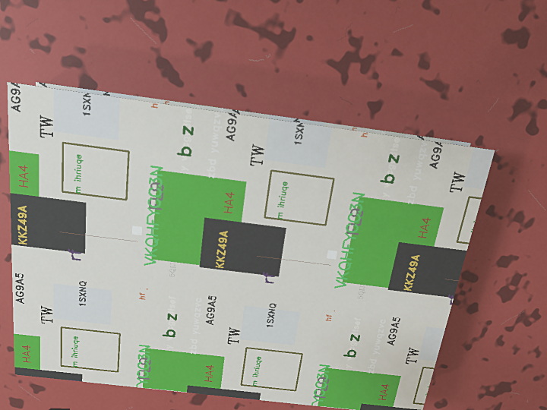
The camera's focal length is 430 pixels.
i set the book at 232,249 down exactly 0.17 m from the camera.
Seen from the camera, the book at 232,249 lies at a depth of 0.17 m.
